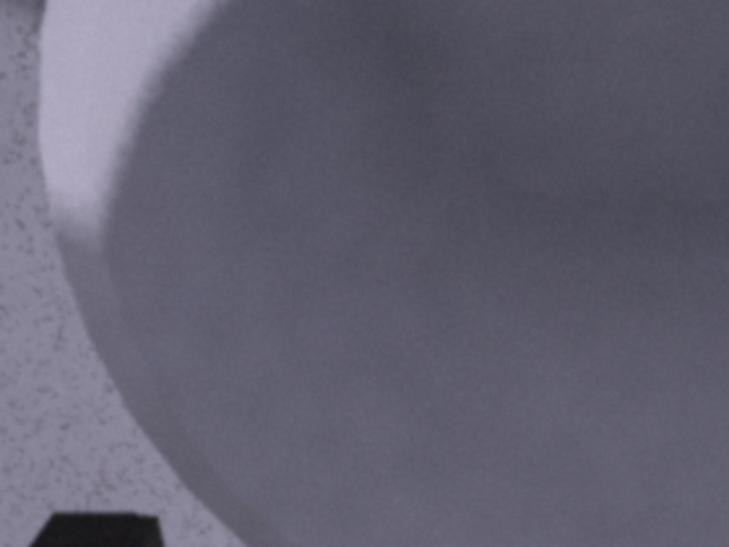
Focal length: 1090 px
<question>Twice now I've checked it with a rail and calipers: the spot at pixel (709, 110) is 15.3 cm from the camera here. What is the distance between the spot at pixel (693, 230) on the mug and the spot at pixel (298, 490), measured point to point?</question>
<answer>8.7 cm</answer>
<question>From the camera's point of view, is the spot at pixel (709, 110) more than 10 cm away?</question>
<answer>yes</answer>
